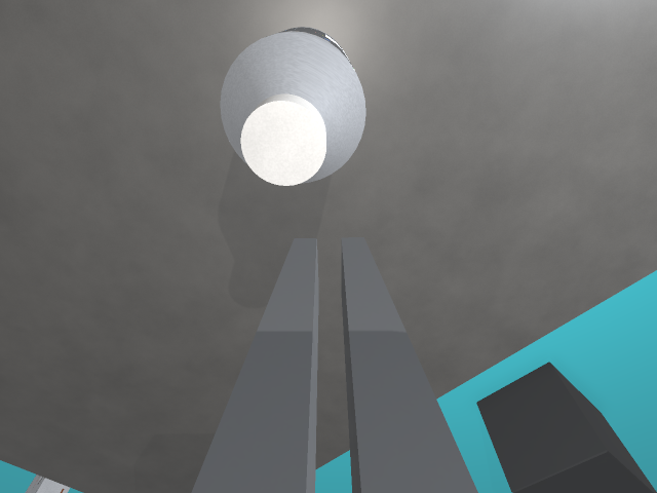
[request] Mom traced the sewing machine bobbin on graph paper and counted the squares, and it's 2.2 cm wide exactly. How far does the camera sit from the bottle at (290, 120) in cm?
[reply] 13.1 cm
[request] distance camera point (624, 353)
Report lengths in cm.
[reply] 158.6 cm
